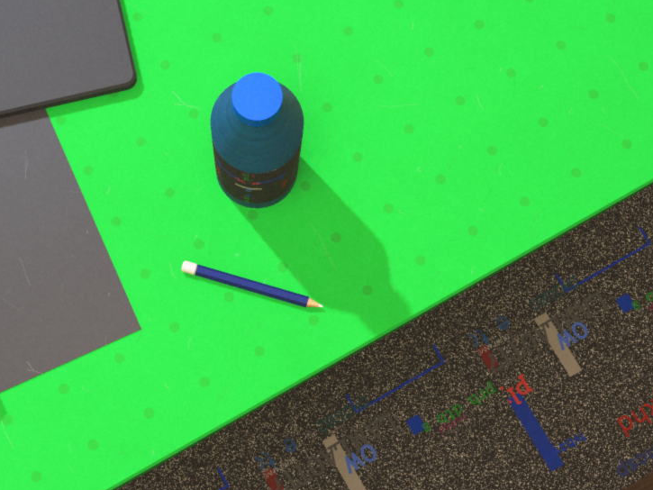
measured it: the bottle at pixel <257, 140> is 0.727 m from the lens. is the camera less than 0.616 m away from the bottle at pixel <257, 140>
No.
